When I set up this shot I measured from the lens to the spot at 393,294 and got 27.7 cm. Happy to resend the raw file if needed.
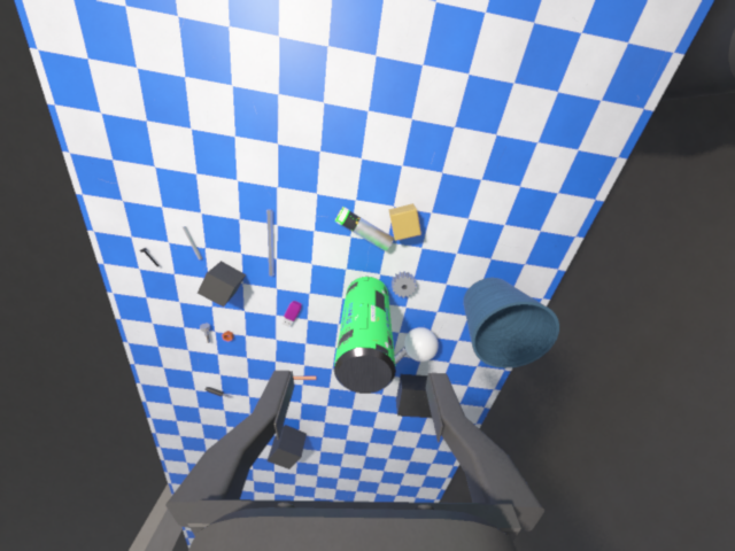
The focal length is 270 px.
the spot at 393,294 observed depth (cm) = 27.7
